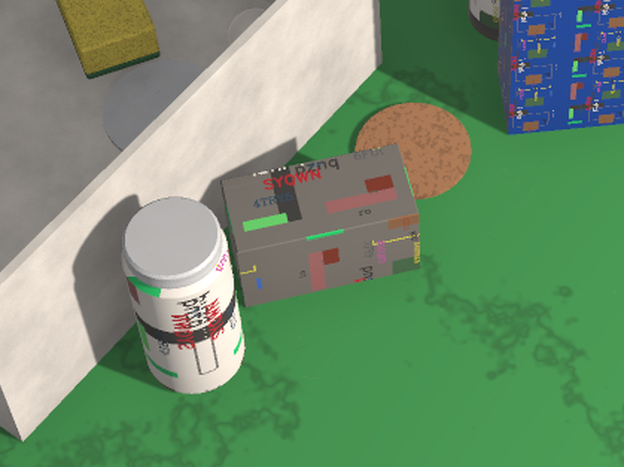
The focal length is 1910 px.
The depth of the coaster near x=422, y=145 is 142.8 cm.
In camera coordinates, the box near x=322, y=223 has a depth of 130.3 cm.
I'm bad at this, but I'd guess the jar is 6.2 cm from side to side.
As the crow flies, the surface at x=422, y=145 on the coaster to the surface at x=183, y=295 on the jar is 28.5 cm.
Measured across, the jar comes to 6.4 cm.
